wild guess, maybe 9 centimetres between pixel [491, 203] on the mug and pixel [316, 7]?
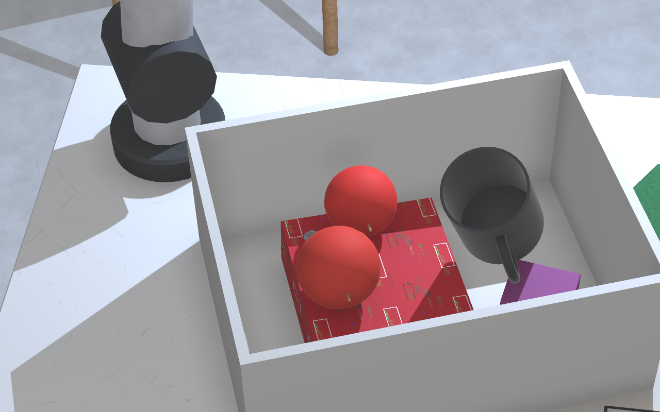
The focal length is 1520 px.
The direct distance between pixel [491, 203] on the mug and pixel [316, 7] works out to 152 centimetres.
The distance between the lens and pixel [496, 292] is 157 centimetres.
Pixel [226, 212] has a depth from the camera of 159 centimetres.
